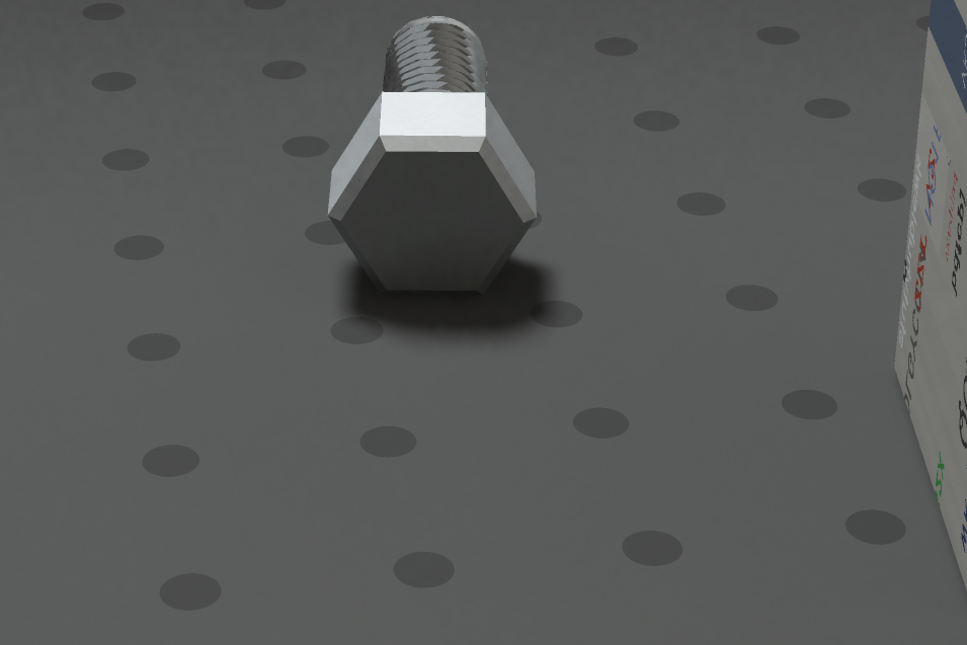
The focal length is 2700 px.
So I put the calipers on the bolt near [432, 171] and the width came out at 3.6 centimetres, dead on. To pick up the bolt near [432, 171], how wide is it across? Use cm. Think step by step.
True span ≈ 3.6 cm (from the question)
Answer: 3.6 cm
